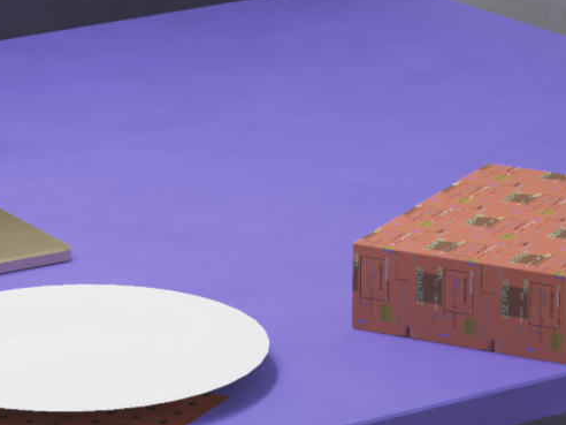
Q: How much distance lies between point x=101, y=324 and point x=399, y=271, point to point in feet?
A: 0.7
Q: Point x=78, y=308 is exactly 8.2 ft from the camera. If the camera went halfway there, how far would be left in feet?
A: 4.1
